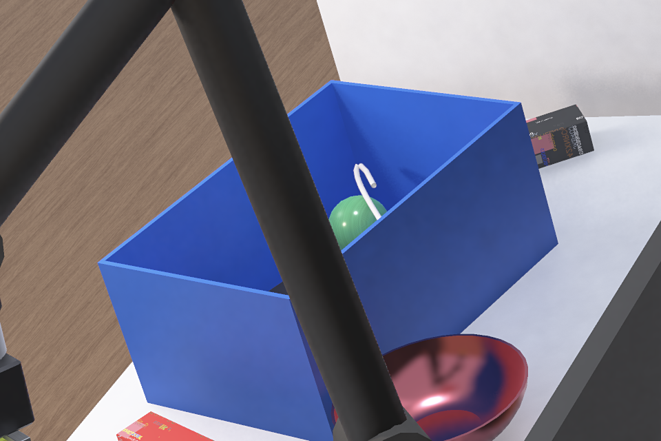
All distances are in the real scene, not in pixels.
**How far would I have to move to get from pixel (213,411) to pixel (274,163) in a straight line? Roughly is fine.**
around 0.5 metres

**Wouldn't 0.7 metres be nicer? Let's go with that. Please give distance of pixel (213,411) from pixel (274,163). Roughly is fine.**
around 0.5 metres

